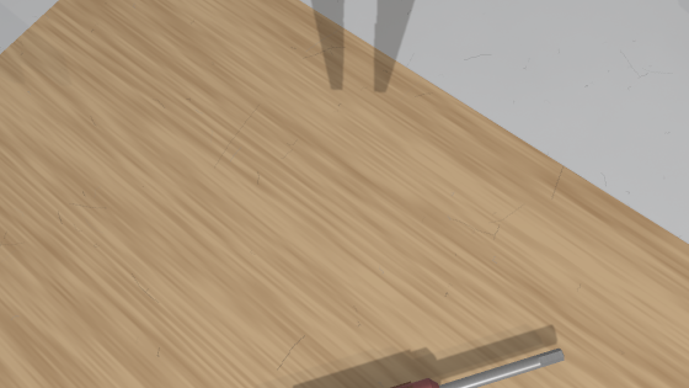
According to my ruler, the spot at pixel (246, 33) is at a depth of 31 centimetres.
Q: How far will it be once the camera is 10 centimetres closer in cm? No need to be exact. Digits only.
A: 21
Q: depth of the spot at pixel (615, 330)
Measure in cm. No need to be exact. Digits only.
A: 24
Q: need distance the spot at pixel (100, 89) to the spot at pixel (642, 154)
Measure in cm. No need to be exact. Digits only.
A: 27
